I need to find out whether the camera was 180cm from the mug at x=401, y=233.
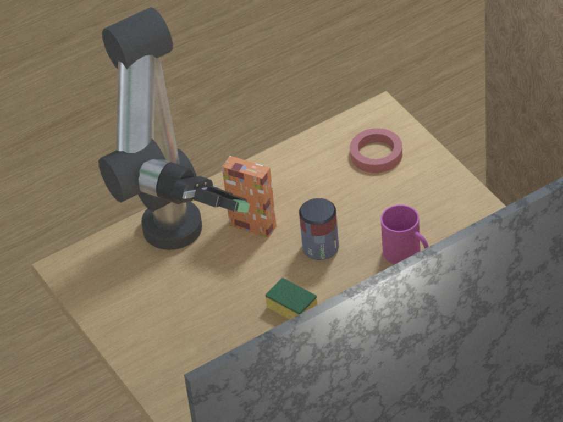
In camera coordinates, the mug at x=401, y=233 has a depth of 418cm.
